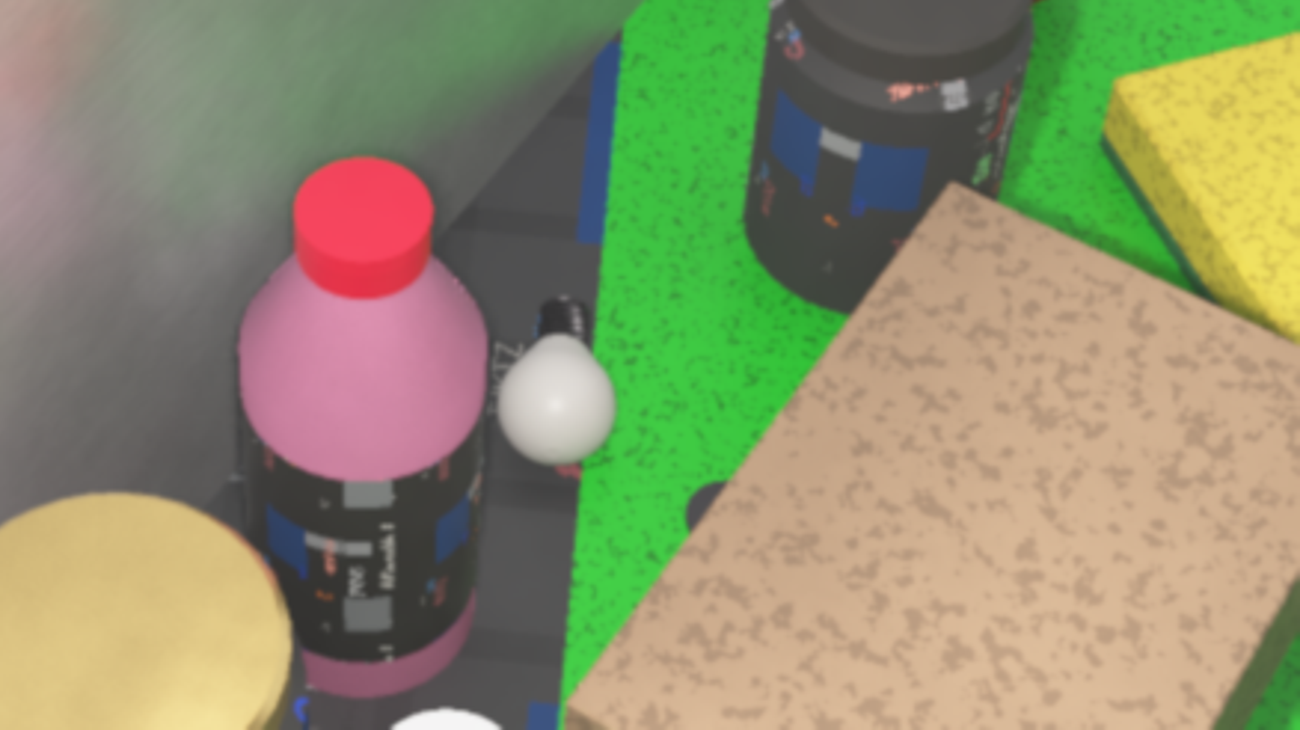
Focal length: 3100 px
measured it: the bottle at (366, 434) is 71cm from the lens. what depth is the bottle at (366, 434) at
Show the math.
Distance from the camera = 71.0 cm, as given
There's nothing to calculate: the depth is 71.0 cm.
